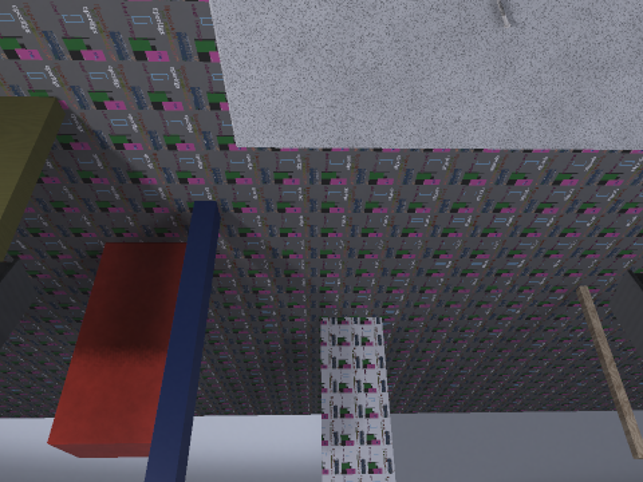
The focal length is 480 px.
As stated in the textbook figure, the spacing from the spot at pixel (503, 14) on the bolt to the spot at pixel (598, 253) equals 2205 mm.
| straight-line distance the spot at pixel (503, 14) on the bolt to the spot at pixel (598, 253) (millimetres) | 2205 |
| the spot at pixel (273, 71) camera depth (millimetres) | 447 |
